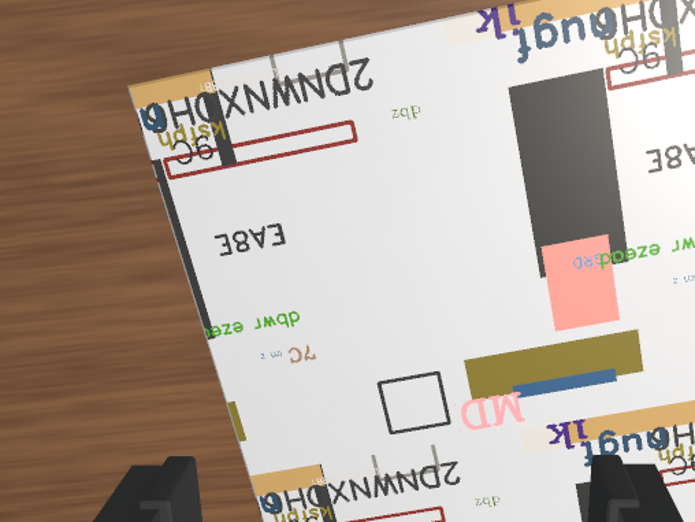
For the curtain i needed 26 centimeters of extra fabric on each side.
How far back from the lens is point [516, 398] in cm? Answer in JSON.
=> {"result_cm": 26}
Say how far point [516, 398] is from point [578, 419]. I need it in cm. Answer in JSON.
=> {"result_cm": 2}
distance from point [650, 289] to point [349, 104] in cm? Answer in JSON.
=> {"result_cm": 11}
